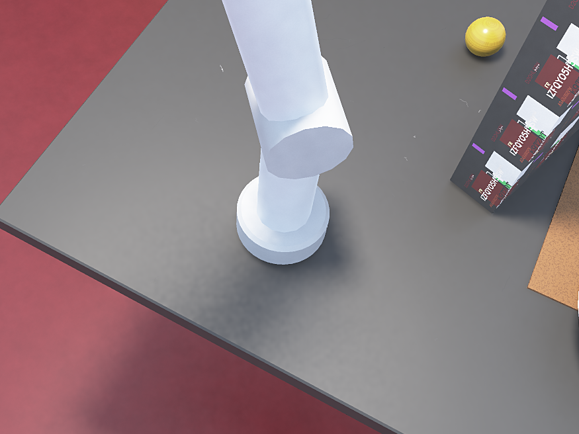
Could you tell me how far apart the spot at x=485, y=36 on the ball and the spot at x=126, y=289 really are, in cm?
47.1 cm
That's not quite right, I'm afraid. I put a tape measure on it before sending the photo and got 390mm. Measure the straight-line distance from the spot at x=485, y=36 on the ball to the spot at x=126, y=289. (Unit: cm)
39 cm
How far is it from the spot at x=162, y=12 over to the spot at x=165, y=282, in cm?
28.6 cm
